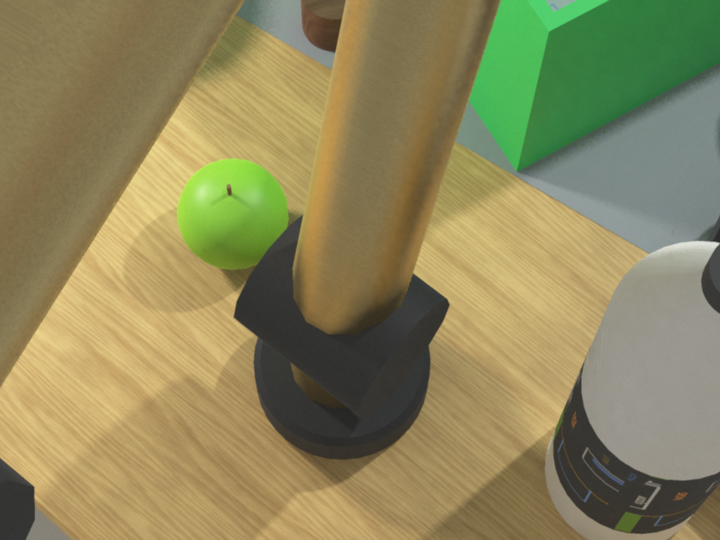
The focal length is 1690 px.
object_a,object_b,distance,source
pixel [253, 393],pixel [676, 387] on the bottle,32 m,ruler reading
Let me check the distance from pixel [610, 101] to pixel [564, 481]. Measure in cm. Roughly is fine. 24 cm.
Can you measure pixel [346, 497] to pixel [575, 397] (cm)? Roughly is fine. 17 cm.
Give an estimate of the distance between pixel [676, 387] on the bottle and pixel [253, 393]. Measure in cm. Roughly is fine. It looks closer to 32 cm, so I'd double-check that 32 m.
